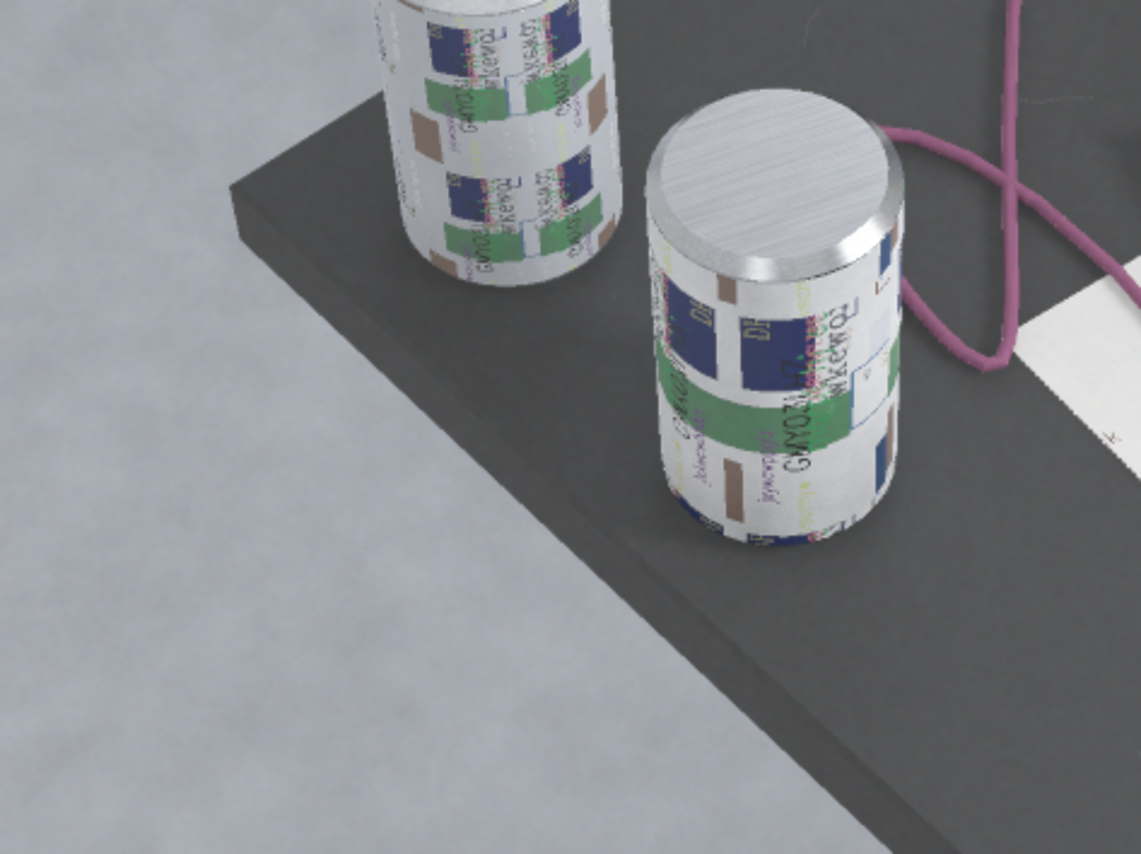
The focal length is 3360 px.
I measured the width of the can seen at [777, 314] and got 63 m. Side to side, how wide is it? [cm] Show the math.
63 m can't be right, so I'll go by the picture.
Distance ~ 87.4 cm
Edges: (654, 318), (898, 318)
Size in pixels = 898 - 654 = 244 px
Real size = distance * size in pixels / focal length = 87.4 * 244 / 3360 = 6.3 cm
